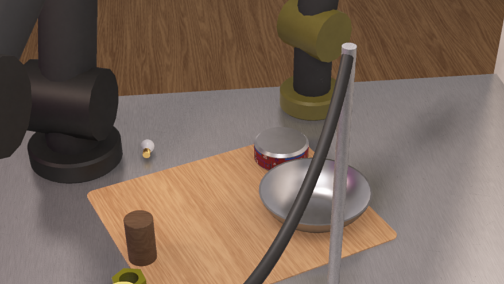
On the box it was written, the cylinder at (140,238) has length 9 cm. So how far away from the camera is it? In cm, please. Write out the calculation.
Physical span: about 9.0 cm (your figure)
Opposite edges: (137, 210), (144, 265)
Apparent span = sqrt((144 - 137)^2 + (265 - 210)^2) = 55 px
Focal length: about 840 px
Depth = focal length * physical span / apparent span = 840 * 9.0 / 55 = 137.5 cm
